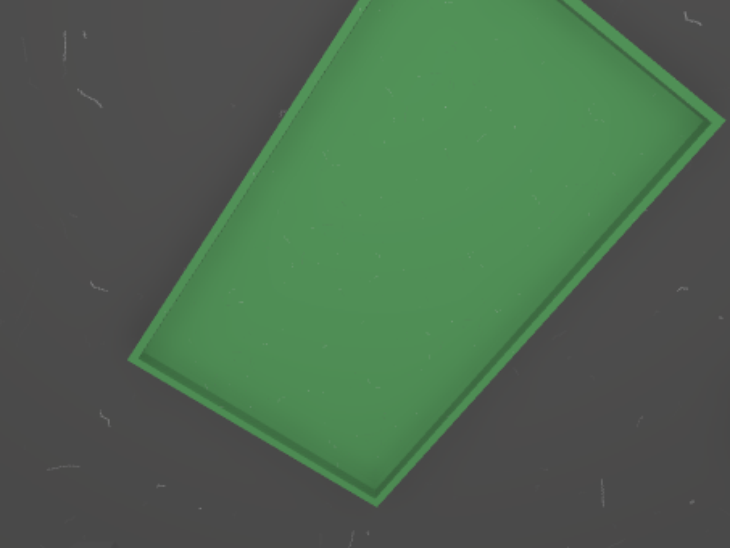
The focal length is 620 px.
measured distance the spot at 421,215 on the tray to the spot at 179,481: 24.7 centimetres
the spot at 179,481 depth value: 42.2 centimetres
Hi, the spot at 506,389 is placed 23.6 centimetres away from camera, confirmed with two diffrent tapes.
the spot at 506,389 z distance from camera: 23.6 centimetres
